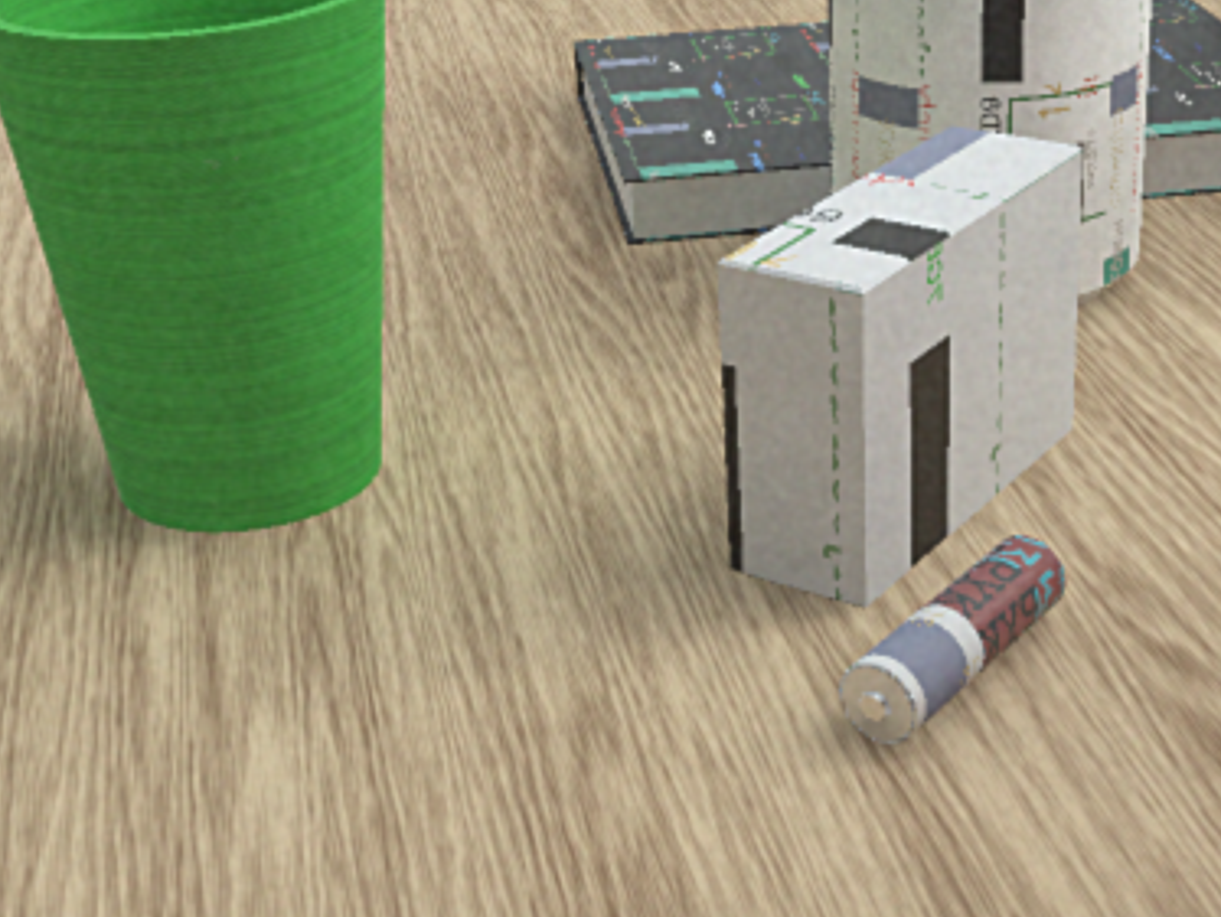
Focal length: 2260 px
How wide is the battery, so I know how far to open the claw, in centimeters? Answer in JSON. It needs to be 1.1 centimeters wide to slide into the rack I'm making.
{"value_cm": 1.4}
